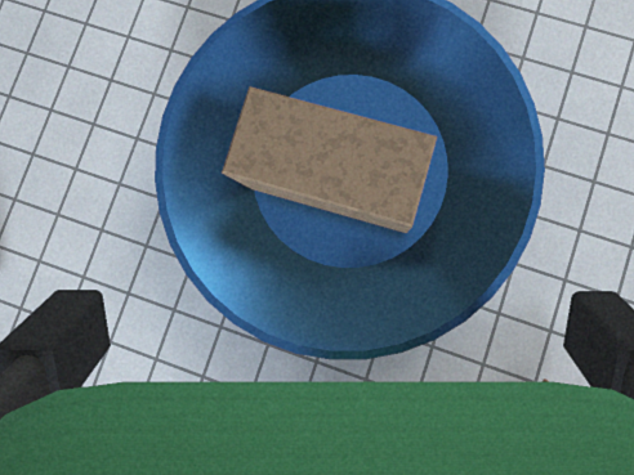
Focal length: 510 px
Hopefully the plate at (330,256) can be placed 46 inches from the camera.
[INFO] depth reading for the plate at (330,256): 8 inches.
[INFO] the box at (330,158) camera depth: 6.4 inches.
